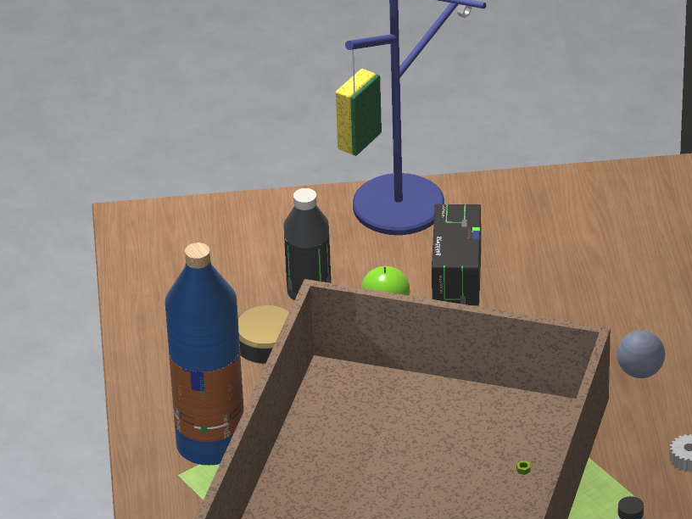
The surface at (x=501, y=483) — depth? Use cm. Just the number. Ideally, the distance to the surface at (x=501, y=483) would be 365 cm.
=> 436
